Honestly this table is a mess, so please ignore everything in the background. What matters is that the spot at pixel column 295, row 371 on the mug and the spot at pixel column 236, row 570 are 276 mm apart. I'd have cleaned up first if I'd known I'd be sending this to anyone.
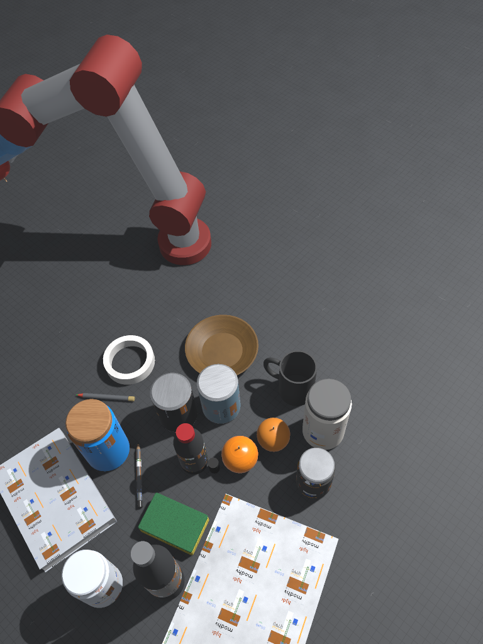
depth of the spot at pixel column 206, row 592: 731 mm
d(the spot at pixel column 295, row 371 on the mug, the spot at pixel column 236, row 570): 276 mm
